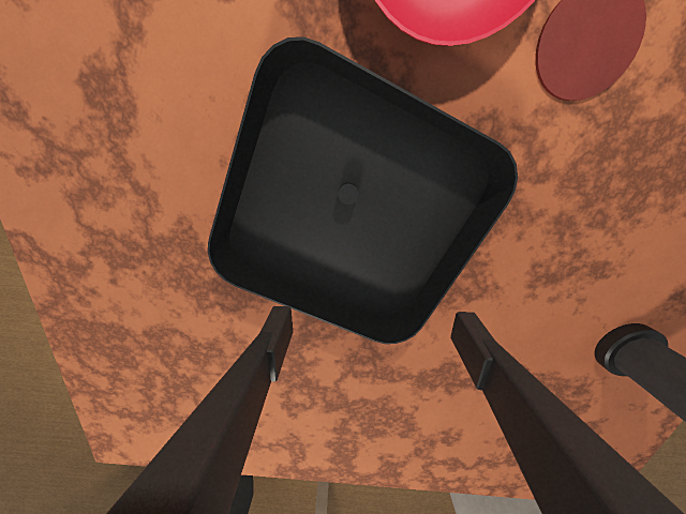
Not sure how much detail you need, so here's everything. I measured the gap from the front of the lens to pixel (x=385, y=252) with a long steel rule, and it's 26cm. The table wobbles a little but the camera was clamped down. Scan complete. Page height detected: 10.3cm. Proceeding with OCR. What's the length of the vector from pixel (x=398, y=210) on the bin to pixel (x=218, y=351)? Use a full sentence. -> The segment joining pixel (x=398, y=210) on the bin and pixel (x=218, y=351) has a length of 27.8cm.
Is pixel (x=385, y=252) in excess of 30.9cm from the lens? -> no
